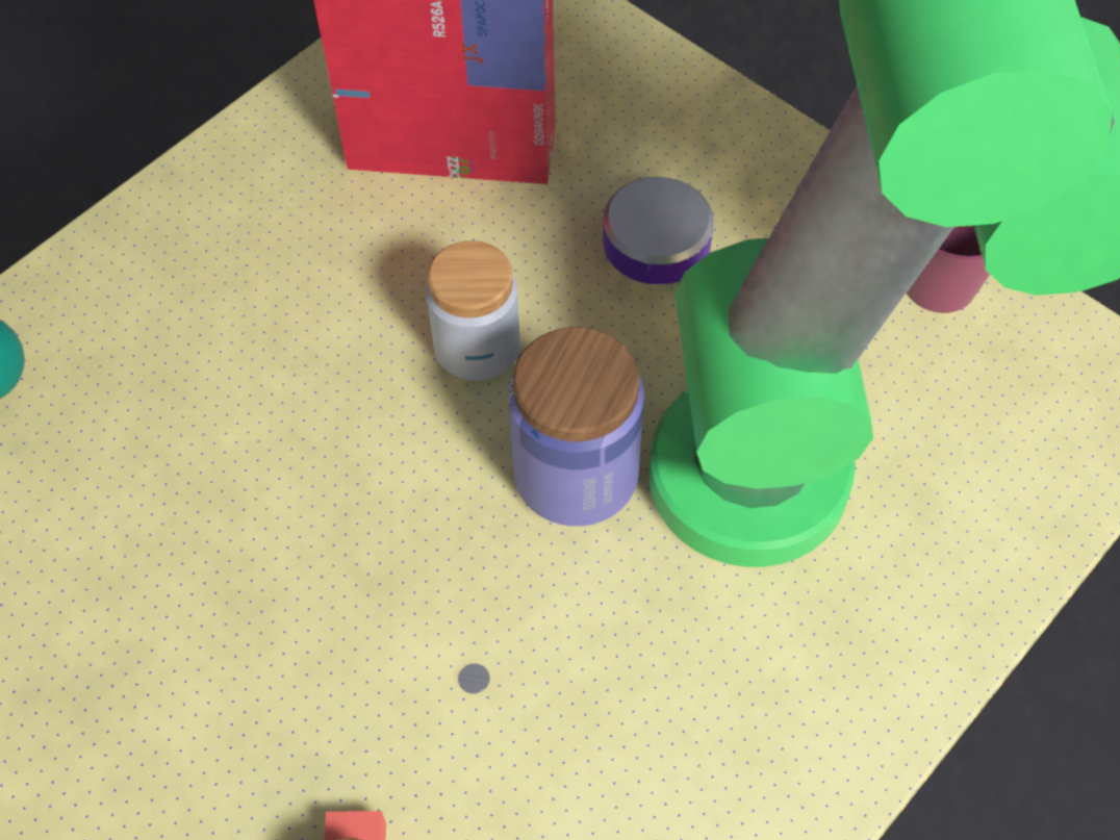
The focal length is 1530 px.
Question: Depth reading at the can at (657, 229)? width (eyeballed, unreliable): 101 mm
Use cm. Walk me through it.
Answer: True size ≈ 8.3 cm
Edges: (603, 231), (712, 231)
Apparent size = 712 − 603 = 109 px
Depth = focal length × true size / apparent size = 1530 × 8.3 / 109 = 116.5 cm
